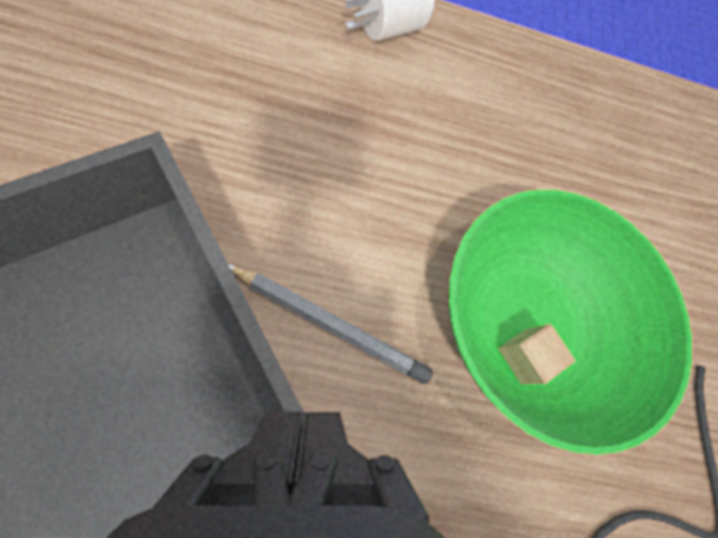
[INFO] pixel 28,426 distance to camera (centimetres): 16.6
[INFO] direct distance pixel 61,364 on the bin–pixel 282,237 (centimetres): 12.6
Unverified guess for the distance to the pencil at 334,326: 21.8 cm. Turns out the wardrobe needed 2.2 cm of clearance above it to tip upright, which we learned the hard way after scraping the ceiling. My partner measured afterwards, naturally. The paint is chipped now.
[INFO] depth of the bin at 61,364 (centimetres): 17.6
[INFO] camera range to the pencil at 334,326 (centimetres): 20.4
